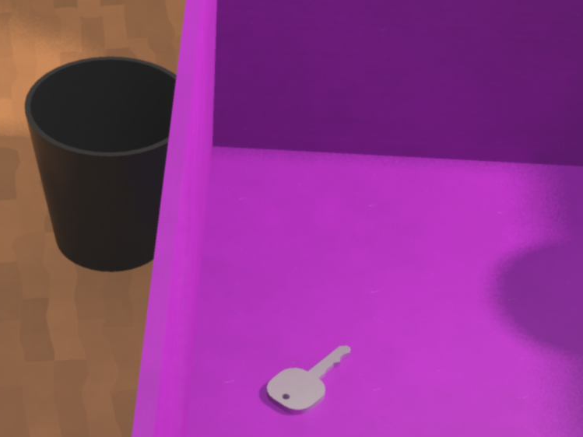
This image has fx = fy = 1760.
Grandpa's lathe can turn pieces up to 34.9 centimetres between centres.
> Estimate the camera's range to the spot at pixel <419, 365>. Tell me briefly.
The depth at the spot at pixel <419, 365> is 91.4 centimetres.
